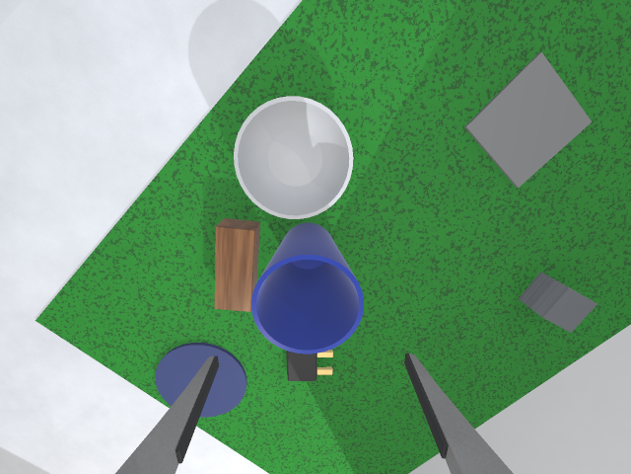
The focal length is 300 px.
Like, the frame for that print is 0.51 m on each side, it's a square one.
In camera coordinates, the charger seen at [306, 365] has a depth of 0.31 m.
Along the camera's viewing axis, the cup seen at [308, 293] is 0.25 m out.
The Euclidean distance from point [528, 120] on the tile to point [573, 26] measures 0.07 m.
